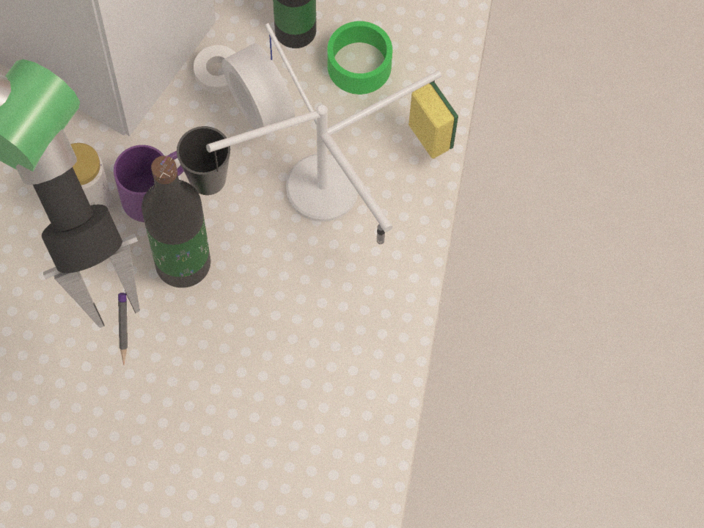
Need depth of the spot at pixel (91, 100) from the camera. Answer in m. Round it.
2.4

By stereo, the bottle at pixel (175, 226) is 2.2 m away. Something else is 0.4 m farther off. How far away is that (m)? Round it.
2.6

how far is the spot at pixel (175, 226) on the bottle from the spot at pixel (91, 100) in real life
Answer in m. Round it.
0.3

